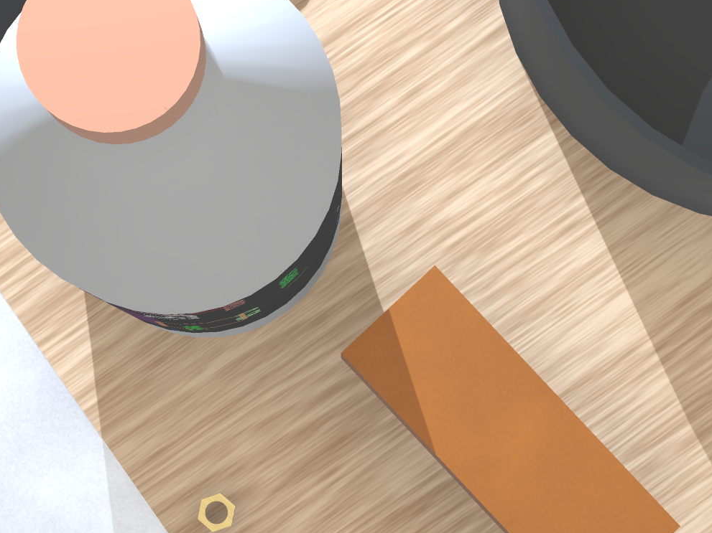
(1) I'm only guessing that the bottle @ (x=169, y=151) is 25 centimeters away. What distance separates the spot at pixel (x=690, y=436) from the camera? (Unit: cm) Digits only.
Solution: 69.8
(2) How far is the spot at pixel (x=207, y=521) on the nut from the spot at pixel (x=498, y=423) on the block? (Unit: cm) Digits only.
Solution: 9.4
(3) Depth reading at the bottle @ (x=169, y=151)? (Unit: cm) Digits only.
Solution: 44.2
